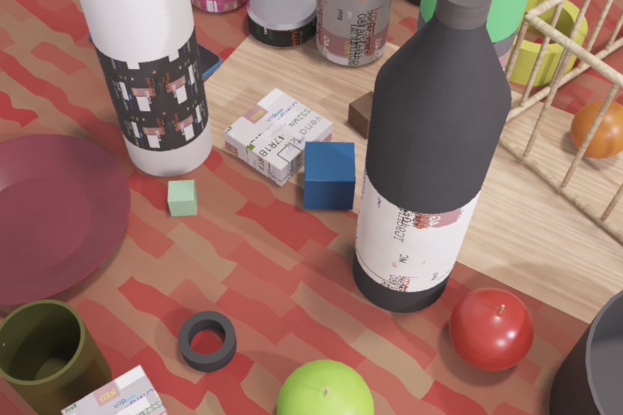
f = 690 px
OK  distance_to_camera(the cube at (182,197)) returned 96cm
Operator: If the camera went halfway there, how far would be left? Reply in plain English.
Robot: It works out to 48cm.
